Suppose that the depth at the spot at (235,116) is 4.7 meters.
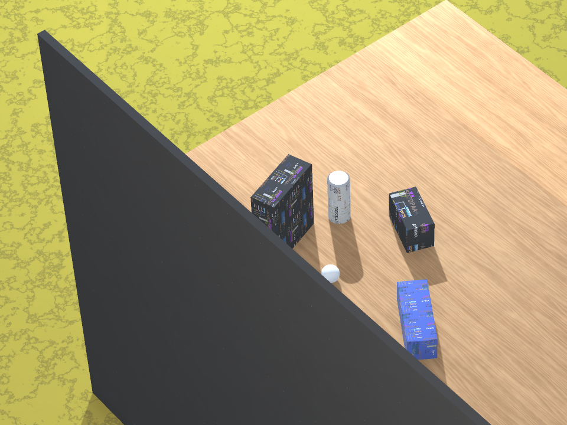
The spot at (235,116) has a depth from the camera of 4.7 meters.
